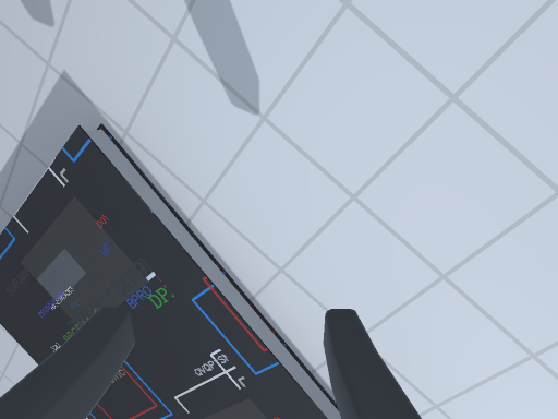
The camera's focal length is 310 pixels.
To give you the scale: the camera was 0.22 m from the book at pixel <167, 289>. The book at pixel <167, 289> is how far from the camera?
0.22 m
